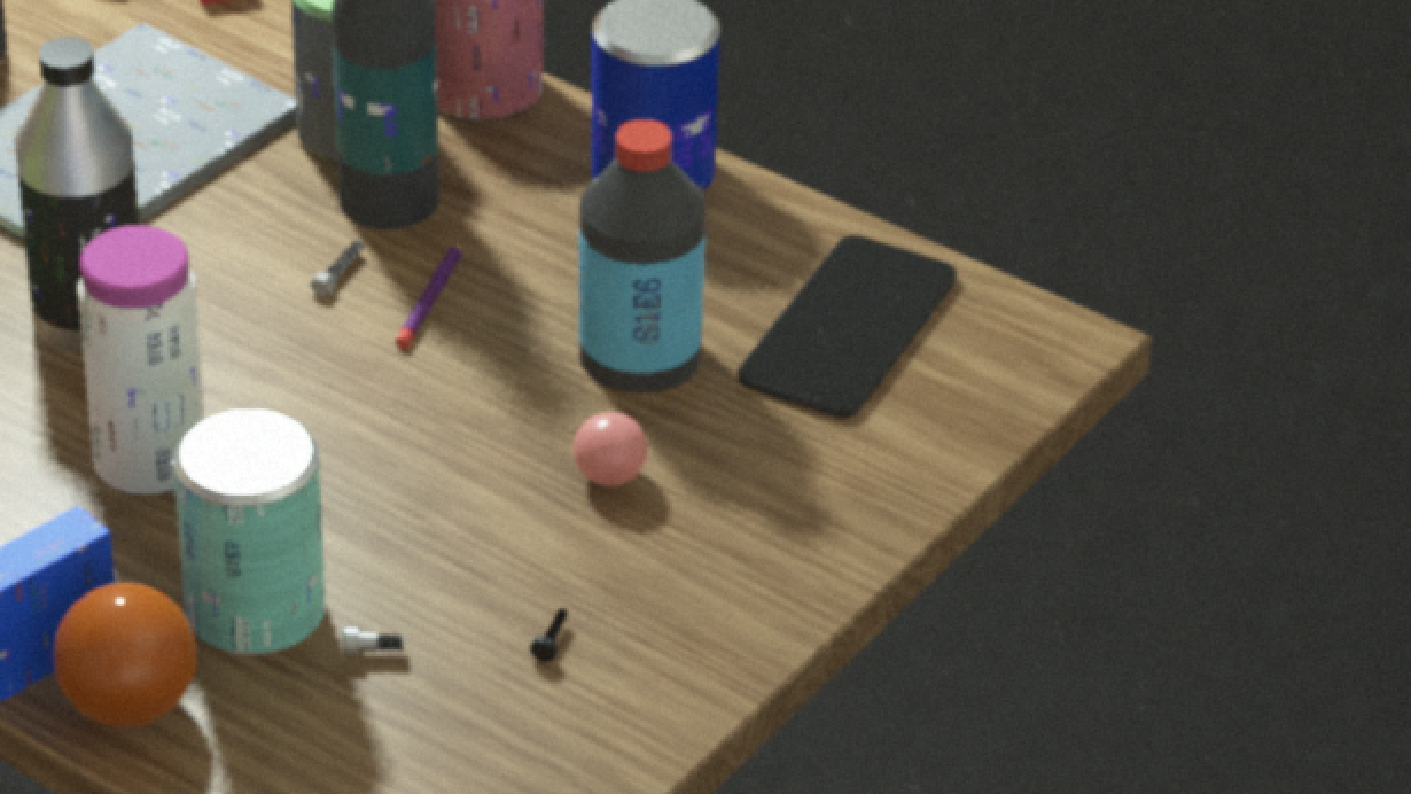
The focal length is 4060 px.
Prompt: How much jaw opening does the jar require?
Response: Roughly 6 cm.

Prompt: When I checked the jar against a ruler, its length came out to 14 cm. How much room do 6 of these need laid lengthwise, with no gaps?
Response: That would be 84 cm.

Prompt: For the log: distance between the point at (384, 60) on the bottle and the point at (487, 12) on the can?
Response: It comes to 12 cm.

